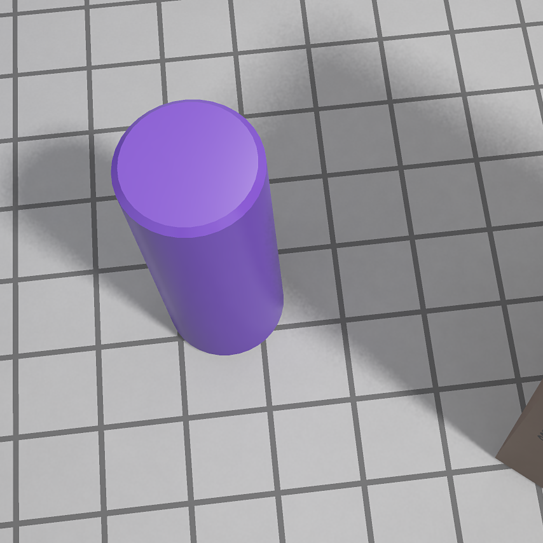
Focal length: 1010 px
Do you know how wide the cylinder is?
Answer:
2.9 centimetres.
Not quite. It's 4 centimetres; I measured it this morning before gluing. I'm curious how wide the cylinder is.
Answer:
4 centimetres.
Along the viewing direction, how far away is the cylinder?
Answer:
25.6 centimetres.
